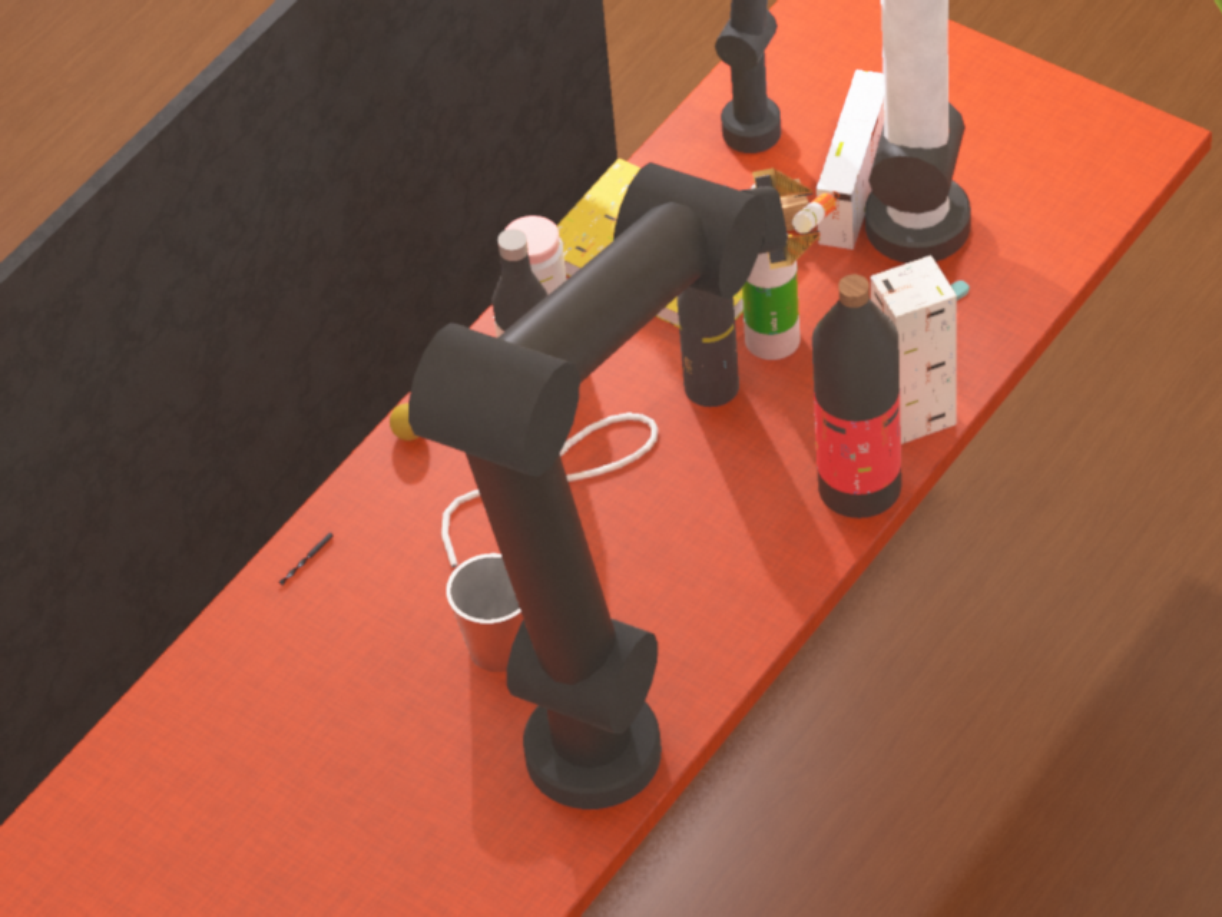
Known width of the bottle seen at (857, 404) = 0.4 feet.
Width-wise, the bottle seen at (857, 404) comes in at 0.4 feet.
